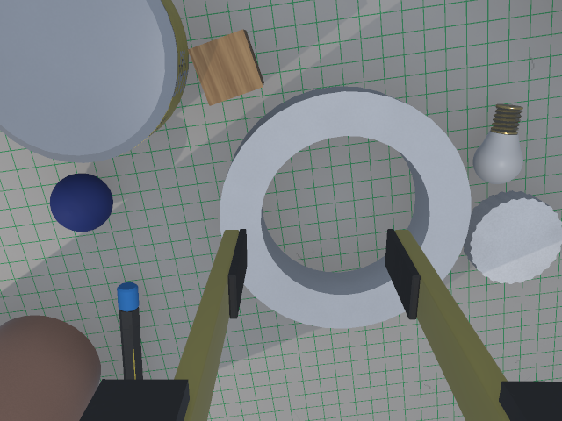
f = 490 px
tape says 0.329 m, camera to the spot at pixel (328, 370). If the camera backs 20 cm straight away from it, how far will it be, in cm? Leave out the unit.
52.9

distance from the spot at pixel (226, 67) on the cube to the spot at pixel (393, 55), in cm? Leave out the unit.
9.1

